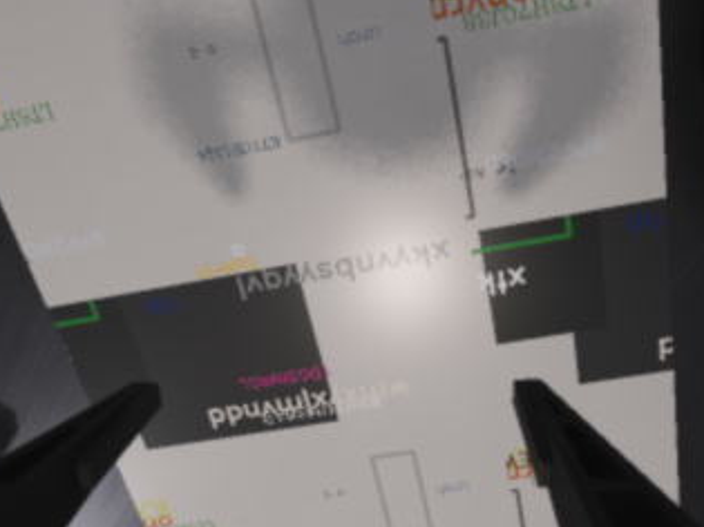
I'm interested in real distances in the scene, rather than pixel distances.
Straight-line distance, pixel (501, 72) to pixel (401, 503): 16.1 cm.
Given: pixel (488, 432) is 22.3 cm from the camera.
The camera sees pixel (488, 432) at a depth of 22.3 cm.
